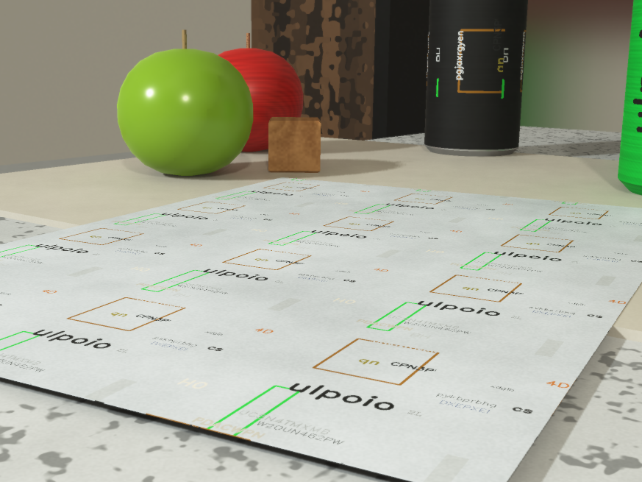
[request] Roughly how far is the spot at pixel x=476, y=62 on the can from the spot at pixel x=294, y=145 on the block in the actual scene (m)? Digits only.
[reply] 0.154
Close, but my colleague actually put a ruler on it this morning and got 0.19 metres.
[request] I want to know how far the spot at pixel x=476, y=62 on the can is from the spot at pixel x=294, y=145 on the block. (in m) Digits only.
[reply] 0.19
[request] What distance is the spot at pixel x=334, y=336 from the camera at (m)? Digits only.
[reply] 0.266
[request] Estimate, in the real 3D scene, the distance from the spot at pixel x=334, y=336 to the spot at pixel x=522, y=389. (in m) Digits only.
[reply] 0.063
